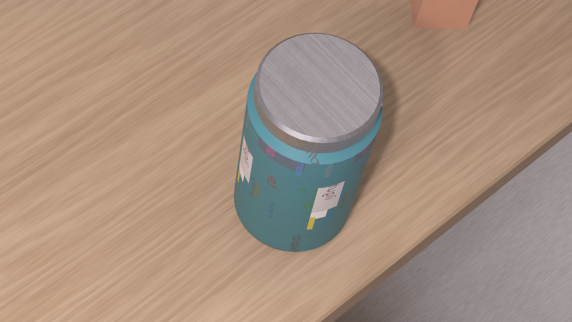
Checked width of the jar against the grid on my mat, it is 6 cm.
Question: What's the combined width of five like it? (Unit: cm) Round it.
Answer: 30 cm.

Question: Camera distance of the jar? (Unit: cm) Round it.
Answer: 51 cm.

